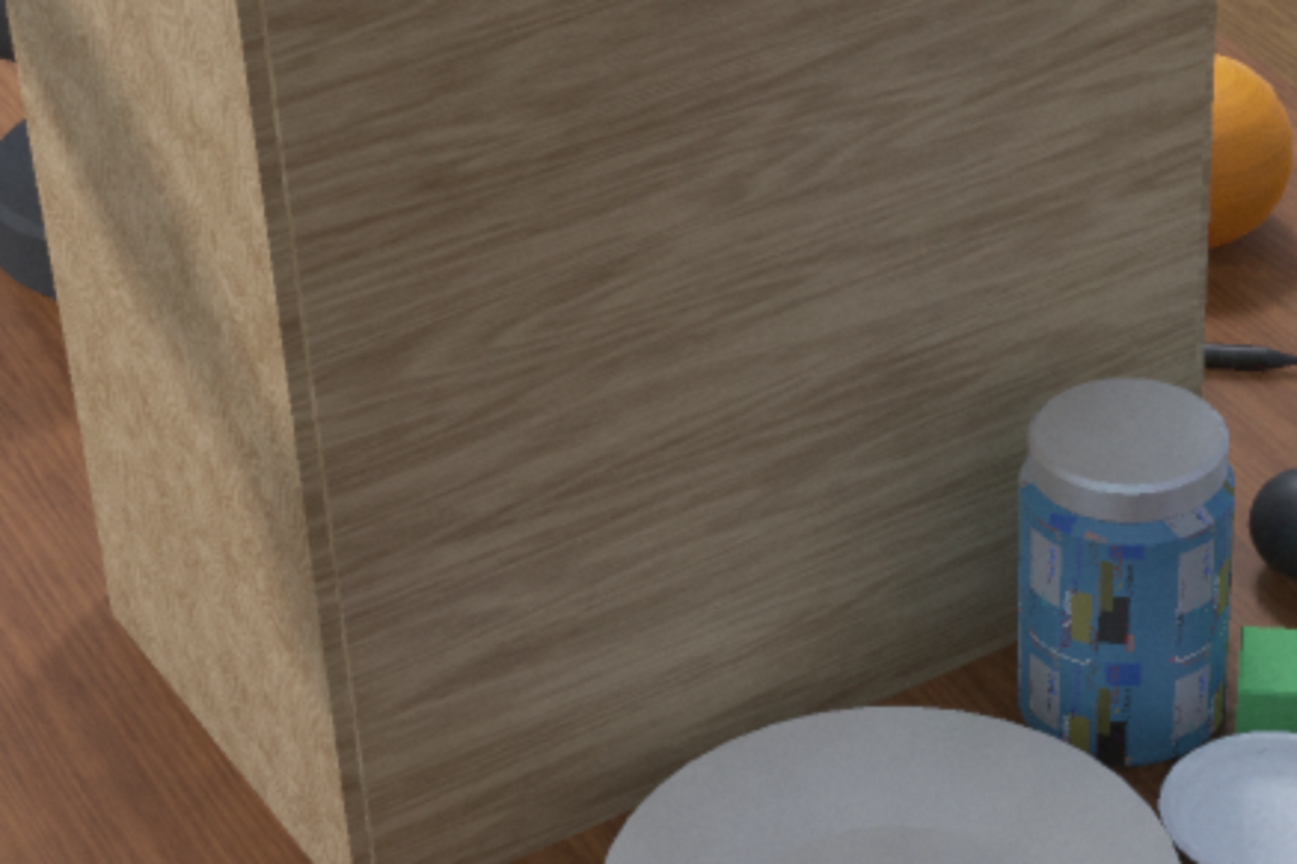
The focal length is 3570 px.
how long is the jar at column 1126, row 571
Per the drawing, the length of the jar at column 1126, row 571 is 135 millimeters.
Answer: 135 millimeters
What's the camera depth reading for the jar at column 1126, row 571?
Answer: 1190 millimeters
